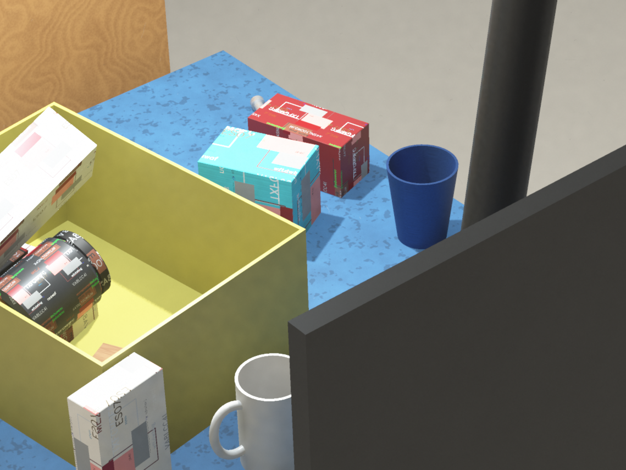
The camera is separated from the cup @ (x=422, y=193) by 2.42 m.
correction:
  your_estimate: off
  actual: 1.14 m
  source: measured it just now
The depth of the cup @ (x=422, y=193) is 1.14 m.
